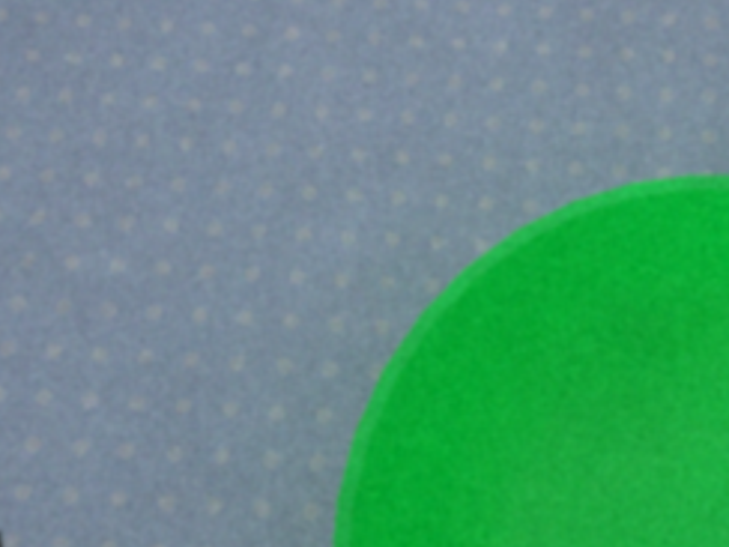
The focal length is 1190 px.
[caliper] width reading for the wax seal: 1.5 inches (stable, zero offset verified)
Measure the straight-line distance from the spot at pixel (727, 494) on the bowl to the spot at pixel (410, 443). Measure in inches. 2.9 inches
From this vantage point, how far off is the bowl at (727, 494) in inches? 10 inches
